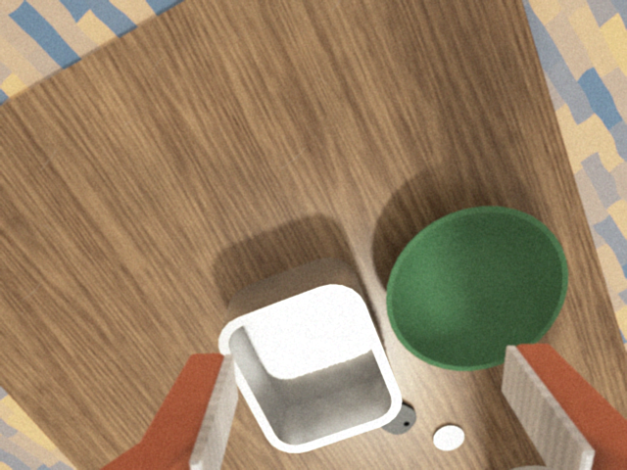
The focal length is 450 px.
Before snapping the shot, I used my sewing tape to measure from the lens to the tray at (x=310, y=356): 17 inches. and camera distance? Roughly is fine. 17 inches.
